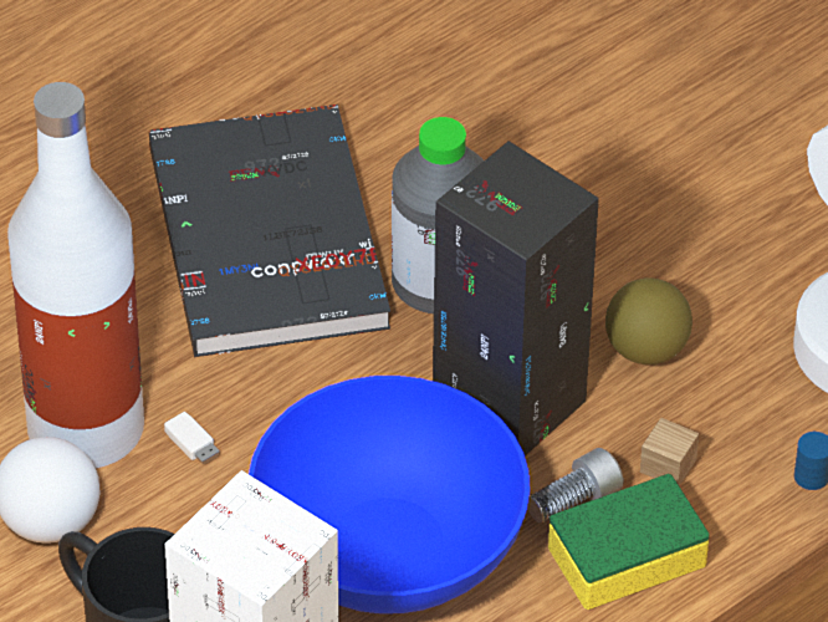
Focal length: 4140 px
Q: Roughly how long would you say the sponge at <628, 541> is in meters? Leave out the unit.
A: 0.09
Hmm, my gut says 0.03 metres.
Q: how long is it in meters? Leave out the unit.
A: 0.09
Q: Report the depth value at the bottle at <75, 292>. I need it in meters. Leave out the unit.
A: 2.53
